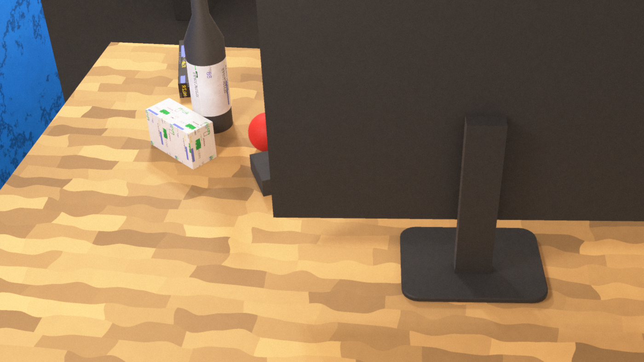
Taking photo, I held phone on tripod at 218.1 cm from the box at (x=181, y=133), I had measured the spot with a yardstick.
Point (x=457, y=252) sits 182.3 cm from the camera.
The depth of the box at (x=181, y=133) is 218.1 cm.
